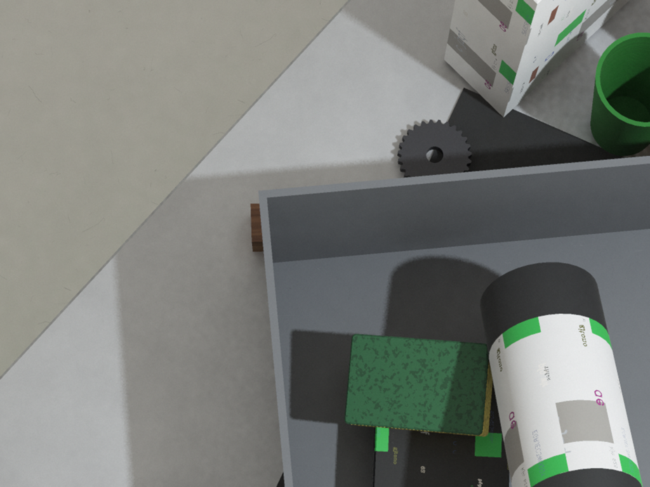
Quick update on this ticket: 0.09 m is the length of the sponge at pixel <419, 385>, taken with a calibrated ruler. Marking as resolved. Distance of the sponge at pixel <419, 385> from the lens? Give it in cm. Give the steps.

Actual span ≈ 9.0 cm, as given
Endpoints: (347, 378), (491, 390)
Apparent span = √((491 - 347)² + (390 - 378)²) = 144 px
Focal length ≈ 2030 px
Depth = focal length · actual span / apparent span = 2030 · 9.0 / 144 = 126.9 cm
